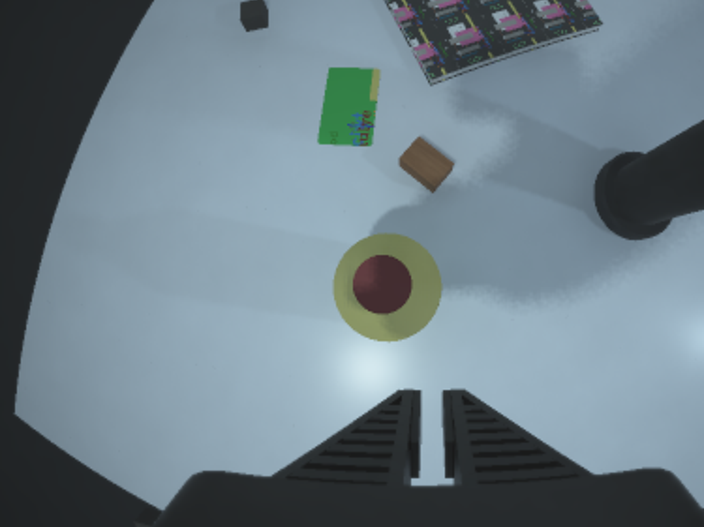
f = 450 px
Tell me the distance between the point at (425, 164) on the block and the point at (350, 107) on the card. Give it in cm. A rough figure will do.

Close to 10 cm.

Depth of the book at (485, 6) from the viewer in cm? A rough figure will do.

41 cm from the camera.

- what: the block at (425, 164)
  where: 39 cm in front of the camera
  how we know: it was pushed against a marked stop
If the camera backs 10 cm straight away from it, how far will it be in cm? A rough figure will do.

That comes to 49 cm.

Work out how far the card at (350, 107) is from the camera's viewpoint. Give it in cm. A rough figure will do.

43 cm.

